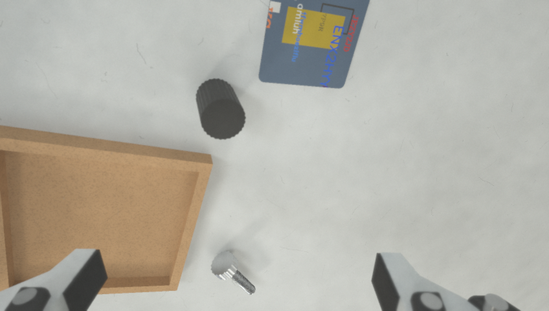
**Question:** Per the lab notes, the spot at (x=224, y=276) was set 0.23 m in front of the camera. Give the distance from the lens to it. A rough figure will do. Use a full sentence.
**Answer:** The camera is separated from the spot at (x=224, y=276) by 0.23 m.

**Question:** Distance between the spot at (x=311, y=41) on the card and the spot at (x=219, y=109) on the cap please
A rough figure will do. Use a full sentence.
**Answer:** The 3D distance between the spot at (x=311, y=41) on the card and the spot at (x=219, y=109) on the cap comes to 0.07 m.

